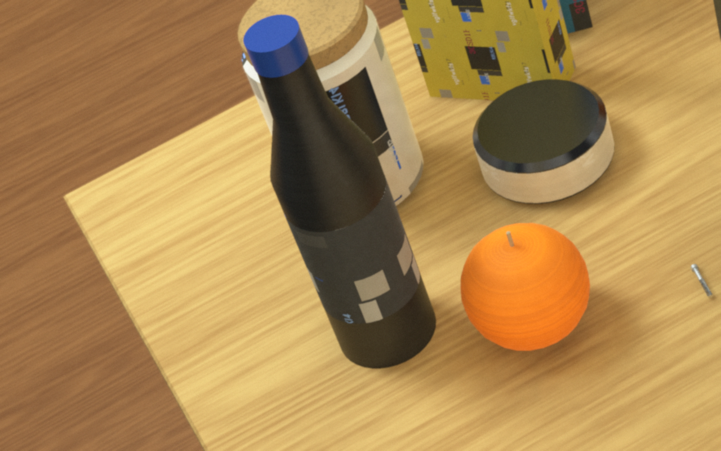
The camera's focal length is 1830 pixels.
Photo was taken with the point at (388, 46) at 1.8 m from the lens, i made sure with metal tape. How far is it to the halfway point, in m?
0.9 m

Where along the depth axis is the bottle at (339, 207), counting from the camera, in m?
1.374 m

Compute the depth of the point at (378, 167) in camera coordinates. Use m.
1.394 m

